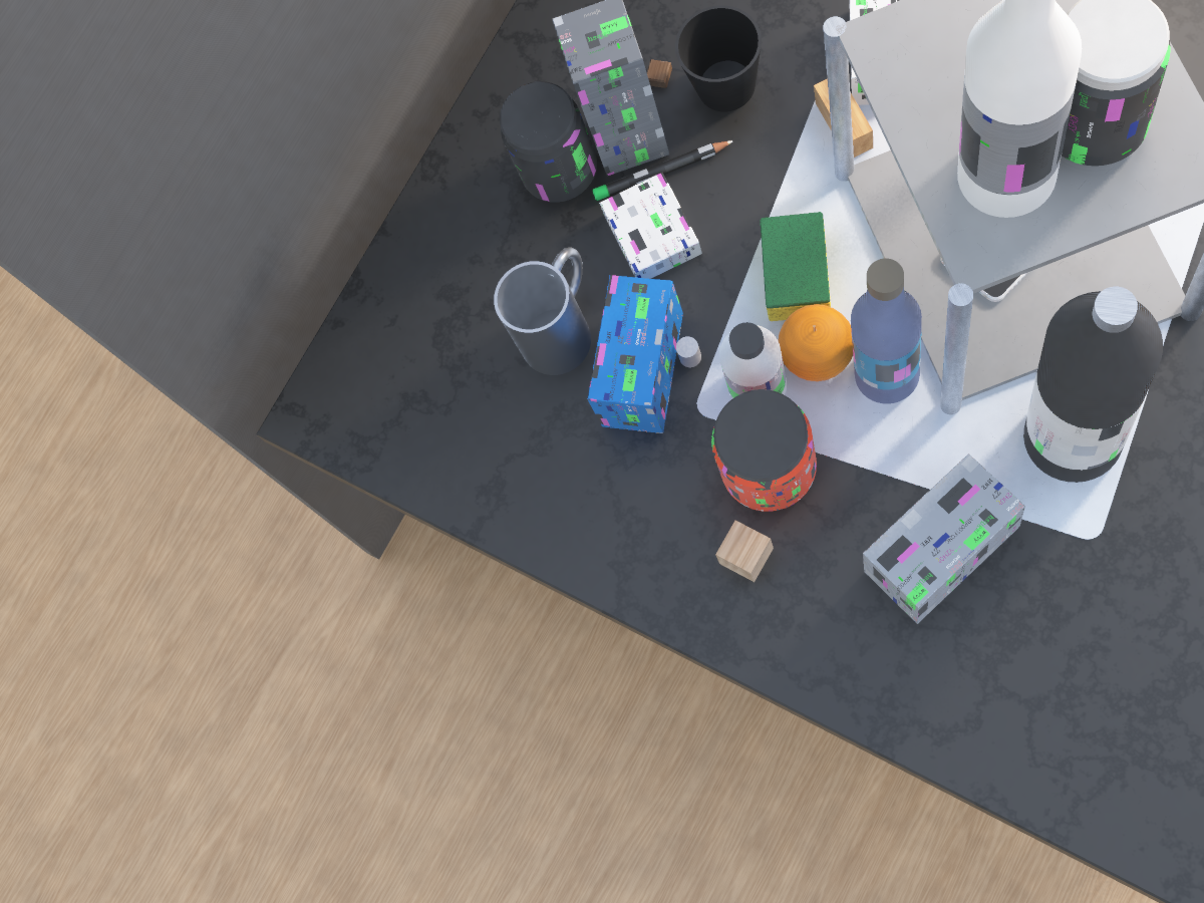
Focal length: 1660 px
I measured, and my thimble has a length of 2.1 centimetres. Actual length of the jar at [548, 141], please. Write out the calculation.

Distance ≈ 159.8 cm
Endpoints: (523, 85), (572, 197)
Size in pixels = √((572 − 523)² + (197 − 85)²) = 122 px
Physical size = distance × size in pixels ÷ focal length = 159.8 × 122 ÷ 1660 = 11.7 cm
